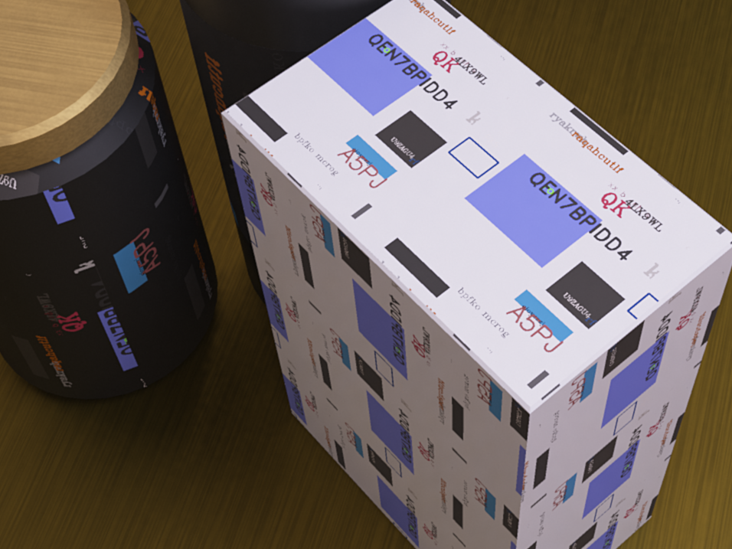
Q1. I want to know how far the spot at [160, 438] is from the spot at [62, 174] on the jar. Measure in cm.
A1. 12.6 cm

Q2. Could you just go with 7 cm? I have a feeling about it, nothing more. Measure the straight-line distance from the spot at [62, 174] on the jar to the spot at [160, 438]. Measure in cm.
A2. 12.6 cm

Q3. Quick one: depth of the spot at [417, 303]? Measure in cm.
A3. 28.8 cm

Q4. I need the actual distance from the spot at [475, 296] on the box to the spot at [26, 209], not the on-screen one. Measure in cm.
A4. 14 cm

